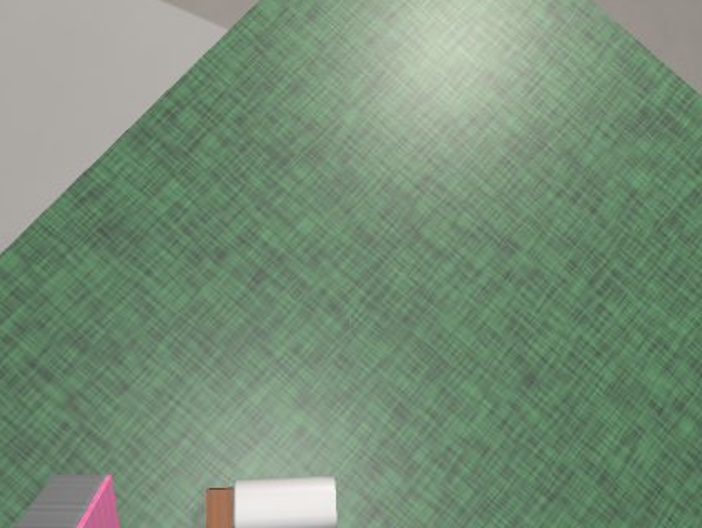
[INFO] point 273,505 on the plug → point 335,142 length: 0.16 meters
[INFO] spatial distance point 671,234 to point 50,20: 0.299 meters
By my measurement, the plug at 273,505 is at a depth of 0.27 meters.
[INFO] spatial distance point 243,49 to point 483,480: 0.22 meters
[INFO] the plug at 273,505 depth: 0.27 meters
